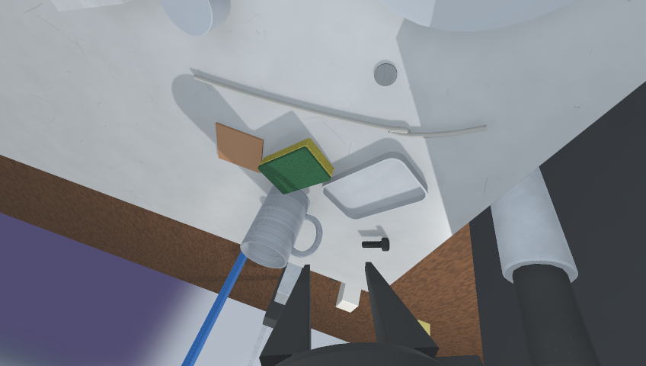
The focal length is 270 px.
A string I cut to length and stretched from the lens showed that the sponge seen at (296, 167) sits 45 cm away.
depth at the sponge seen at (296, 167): 45 cm
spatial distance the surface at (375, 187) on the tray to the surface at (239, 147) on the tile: 25.1 cm
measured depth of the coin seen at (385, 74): 33 cm
